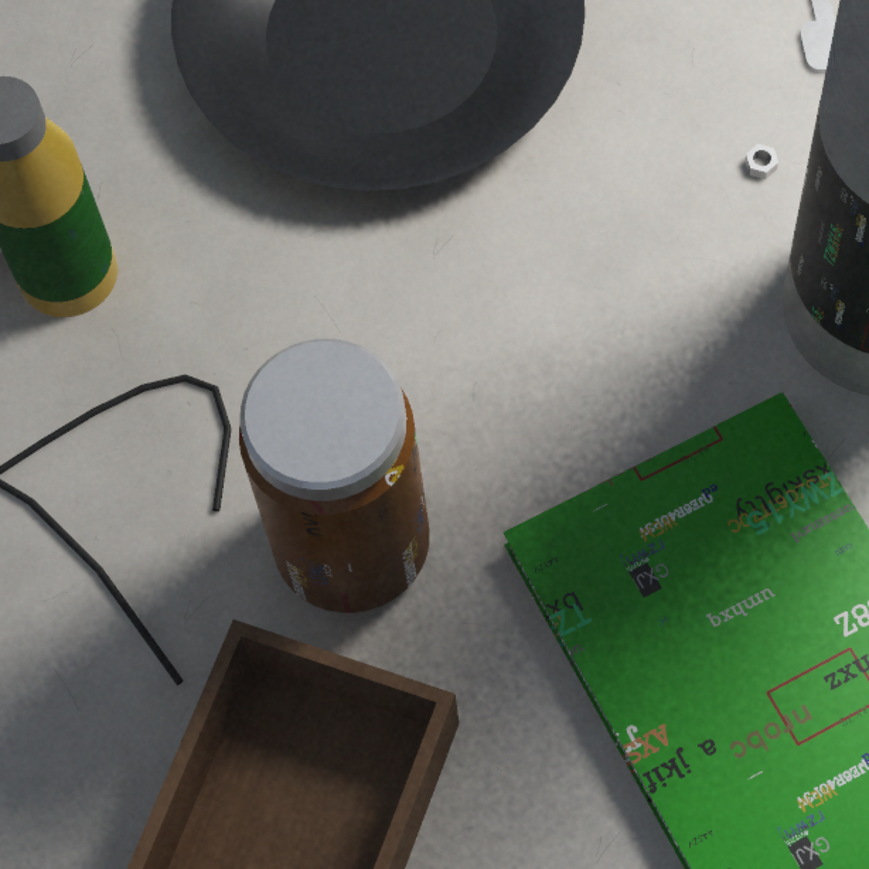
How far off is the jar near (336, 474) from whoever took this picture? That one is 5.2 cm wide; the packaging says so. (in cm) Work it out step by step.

Real span = 5.2 cm (as stated)
Endpoints: (257, 501), (416, 450)
Span in the image = √((416 - 257)² + (501 - 450)²) = 167 px
Focal length ≈ 2350 px
Distance from the camera = focal length · real span / span in the image = 2350 · 5.2 / 167 = 73.2 cm
